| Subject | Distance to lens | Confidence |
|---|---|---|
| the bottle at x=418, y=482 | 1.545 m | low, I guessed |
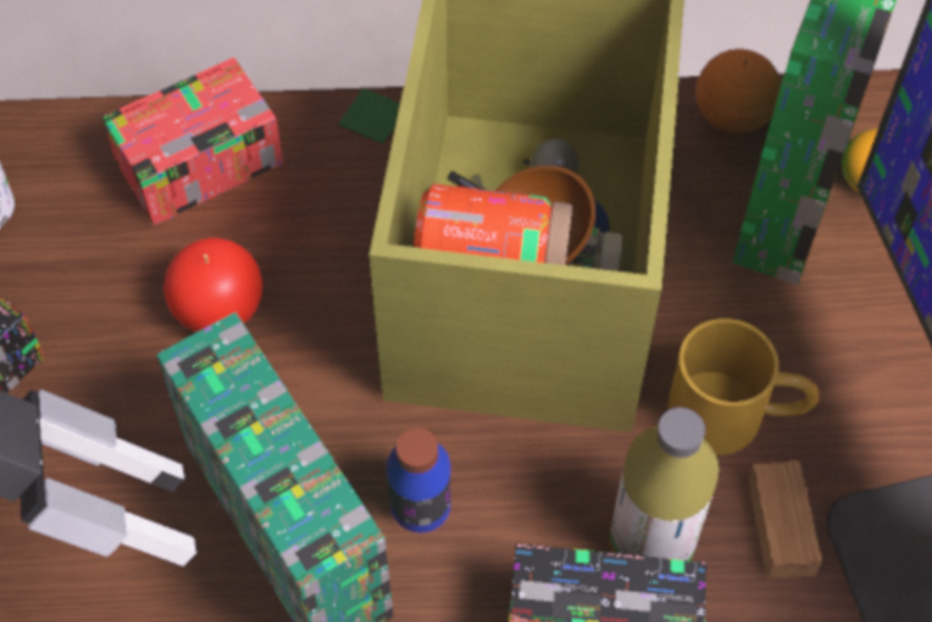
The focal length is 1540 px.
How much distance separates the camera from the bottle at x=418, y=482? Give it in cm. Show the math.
True span ≈ 4.5 cm
Edges: (388, 480), (450, 480)
Span in the image = 450 − 388 = 62 px
Distance from the camera = focal length × true span ÷ span in the image = 1540 × 4.5 ÷ 62 = 111.8 cm
